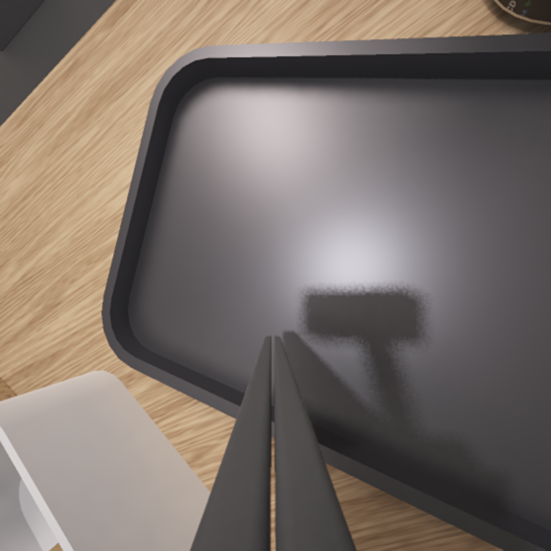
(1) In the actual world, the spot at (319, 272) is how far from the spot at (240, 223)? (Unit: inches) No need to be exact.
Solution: Taking depth into account, the spot at (319, 272) and the spot at (240, 223) are 2 in apart.
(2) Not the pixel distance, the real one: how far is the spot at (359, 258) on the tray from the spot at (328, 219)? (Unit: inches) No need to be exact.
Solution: Measured in 3D, the distance from the spot at (359, 258) on the tray to the spot at (328, 219) is 1 in.
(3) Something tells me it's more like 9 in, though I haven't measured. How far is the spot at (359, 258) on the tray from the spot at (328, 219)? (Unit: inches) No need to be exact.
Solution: In the real scene, the spot at (359, 258) on the tray and the spot at (328, 219) are separated by 1 in, point to point.
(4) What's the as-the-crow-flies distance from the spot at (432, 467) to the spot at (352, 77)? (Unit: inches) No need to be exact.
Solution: A string stretched from the spot at (432, 467) to the spot at (352, 77) would measure 8 in.
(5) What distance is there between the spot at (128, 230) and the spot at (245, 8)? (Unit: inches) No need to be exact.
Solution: The vector from the spot at (128, 230) to the spot at (245, 8) has a length of 6 in.
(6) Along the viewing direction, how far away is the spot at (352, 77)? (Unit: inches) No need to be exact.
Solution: The scene depth at the spot at (352, 77) is 5 in.
